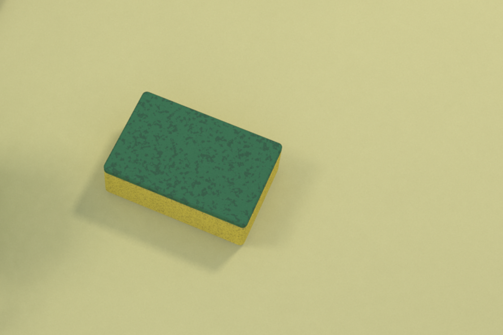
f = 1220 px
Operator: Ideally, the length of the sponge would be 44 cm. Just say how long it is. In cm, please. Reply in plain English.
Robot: 10.9 cm.
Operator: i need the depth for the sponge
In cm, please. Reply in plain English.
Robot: 83.7 cm, roughly.
